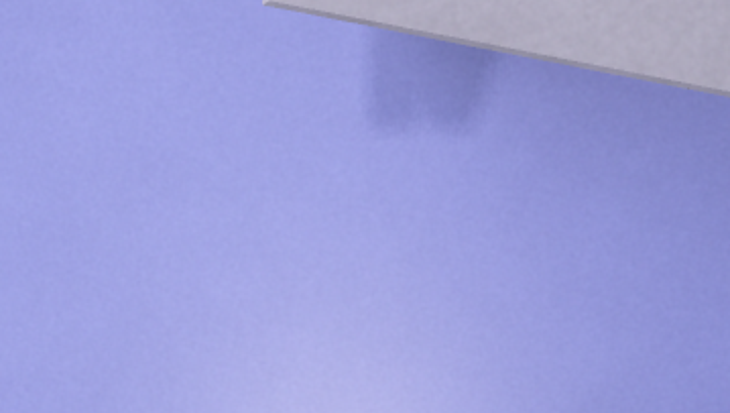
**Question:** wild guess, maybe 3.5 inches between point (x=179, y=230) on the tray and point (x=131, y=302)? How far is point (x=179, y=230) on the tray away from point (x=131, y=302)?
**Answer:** 0.5 inches.

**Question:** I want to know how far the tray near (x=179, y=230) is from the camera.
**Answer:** 5.6 inches.

